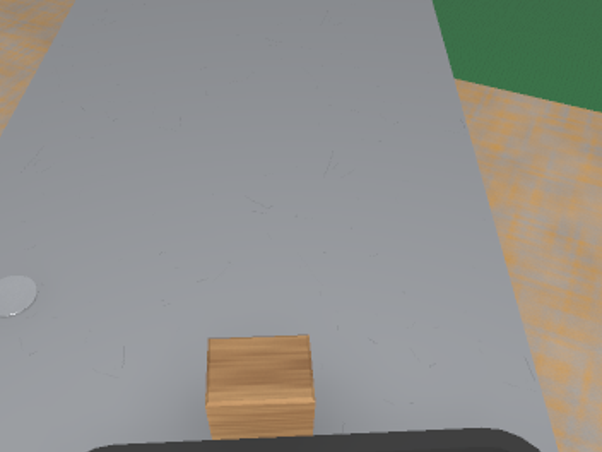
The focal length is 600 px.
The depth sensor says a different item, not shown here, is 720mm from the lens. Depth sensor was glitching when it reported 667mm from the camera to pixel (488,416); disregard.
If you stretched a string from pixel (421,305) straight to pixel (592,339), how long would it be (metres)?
0.074 meters

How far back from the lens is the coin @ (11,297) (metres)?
0.269 meters

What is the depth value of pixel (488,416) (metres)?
0.235 meters

